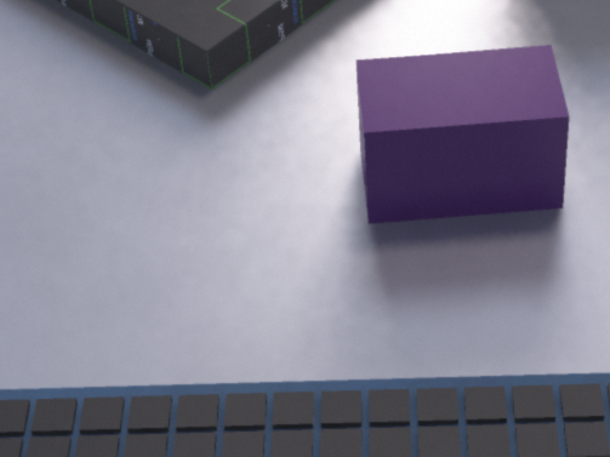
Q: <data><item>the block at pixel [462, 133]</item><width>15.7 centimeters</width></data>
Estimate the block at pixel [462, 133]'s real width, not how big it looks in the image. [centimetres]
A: 15.7 centimeters
